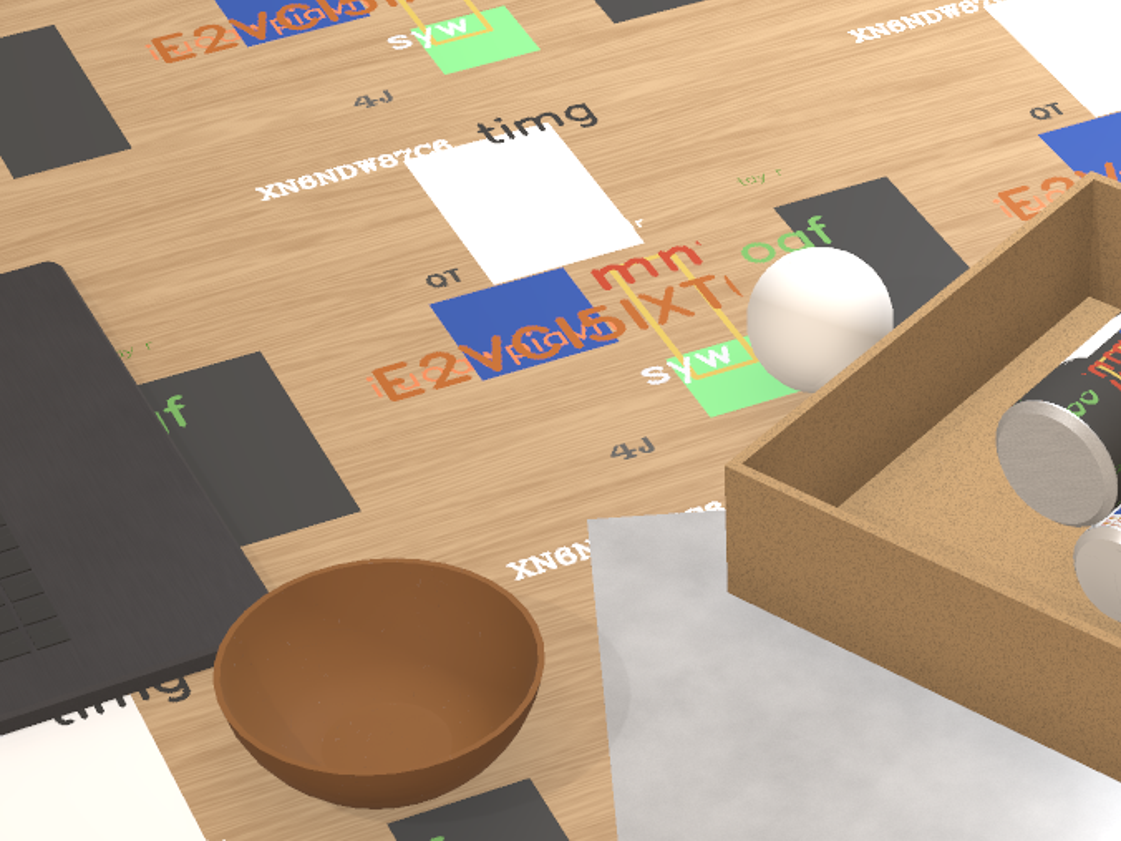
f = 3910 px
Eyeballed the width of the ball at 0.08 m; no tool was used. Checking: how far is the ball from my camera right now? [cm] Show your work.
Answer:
Real size ≈ 7.2 cm
Edge pixels: (756, 358), (870, 267)
Size in pixels = √((870 − 756)² + (358 − 267)²) = 146 px
Distance from the camera = focal length × real size / size in pixels = 3910 × 7.2 / 146 = 192.8 cm
